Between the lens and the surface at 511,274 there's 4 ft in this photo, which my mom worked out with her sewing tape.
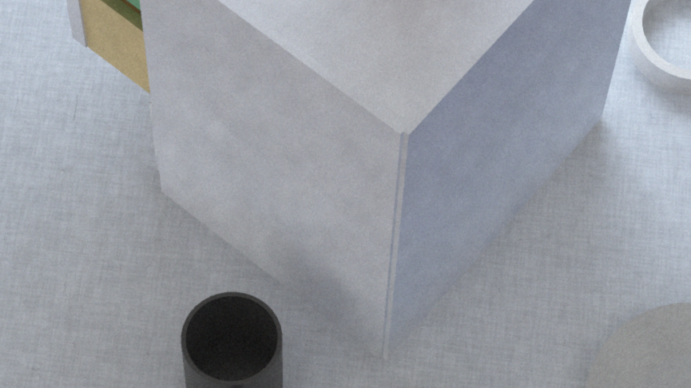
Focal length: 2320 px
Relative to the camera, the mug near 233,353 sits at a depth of 4 ft.
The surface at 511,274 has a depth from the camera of 4 ft.
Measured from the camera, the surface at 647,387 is 4 ft away.
